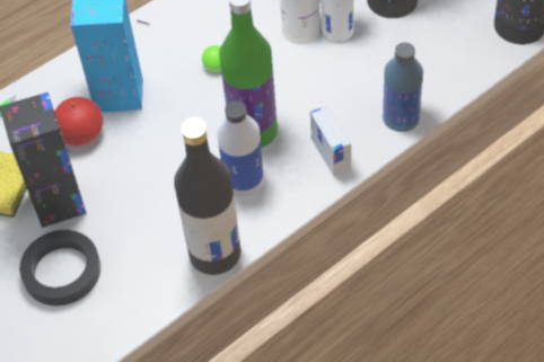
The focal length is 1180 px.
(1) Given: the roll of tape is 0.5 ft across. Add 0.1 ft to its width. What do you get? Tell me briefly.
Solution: That comes to 0.6 ft.
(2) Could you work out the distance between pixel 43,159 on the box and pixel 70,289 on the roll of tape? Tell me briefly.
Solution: It comes to 0.8 ft.
